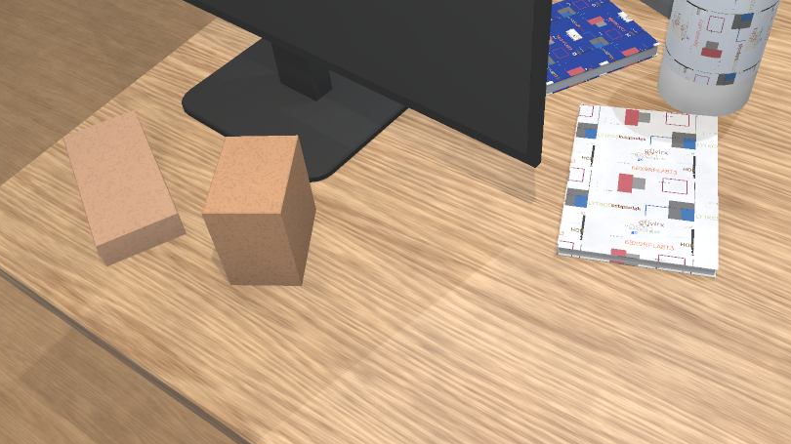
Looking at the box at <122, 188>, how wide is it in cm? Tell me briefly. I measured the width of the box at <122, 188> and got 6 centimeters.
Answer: The width of the box at <122, 188> is 6 centimeters.
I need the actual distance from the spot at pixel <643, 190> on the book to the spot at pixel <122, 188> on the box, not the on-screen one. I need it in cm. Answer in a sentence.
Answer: A straight line from the spot at pixel <643, 190> on the book to the spot at pixel <122, 188> on the box would be 37.7 centimeters long.
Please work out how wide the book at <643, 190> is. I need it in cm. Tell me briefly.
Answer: Edge to edge, the book at <643, 190> spans 9.9 centimeters.
